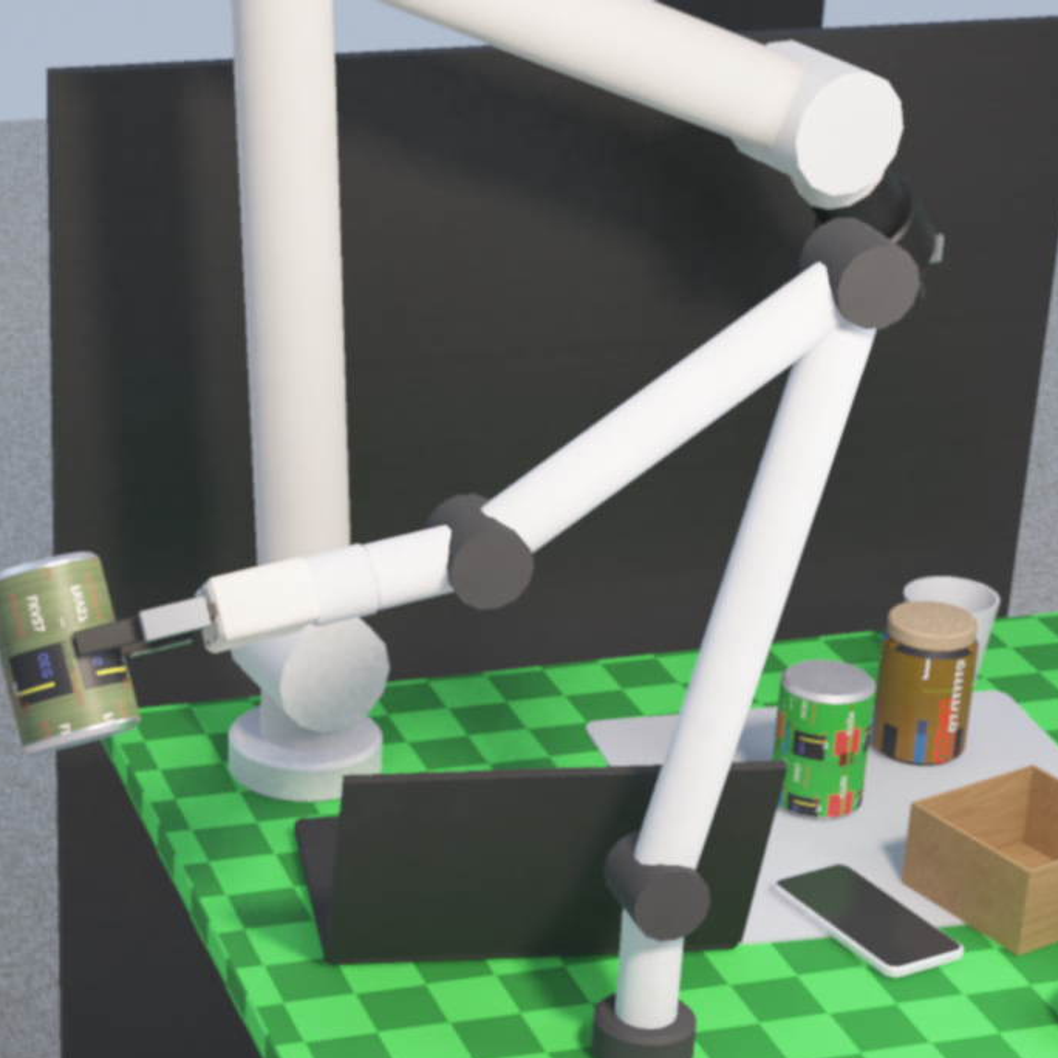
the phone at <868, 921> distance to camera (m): 2.25
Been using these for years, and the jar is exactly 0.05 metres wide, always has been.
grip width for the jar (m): 0.05
